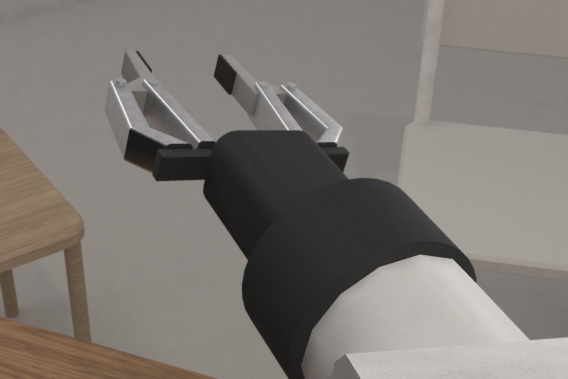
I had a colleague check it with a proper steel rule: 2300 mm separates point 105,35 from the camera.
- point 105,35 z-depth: 2300 mm
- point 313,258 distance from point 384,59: 2051 mm
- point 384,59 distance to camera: 2237 mm
